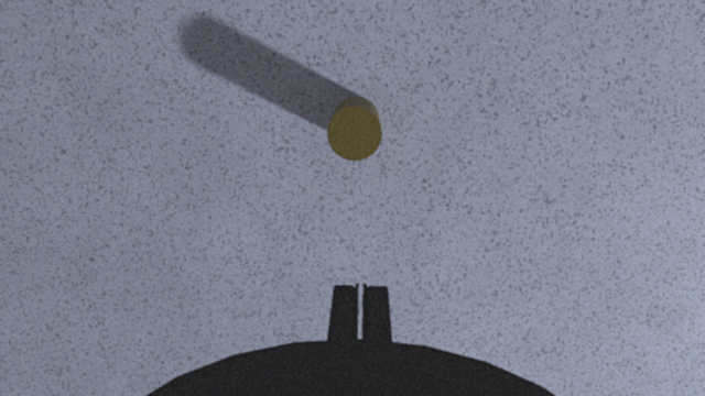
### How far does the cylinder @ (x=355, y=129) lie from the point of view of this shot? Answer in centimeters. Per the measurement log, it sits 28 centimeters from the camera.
28 cm

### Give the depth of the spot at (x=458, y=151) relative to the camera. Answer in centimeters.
33.7 cm

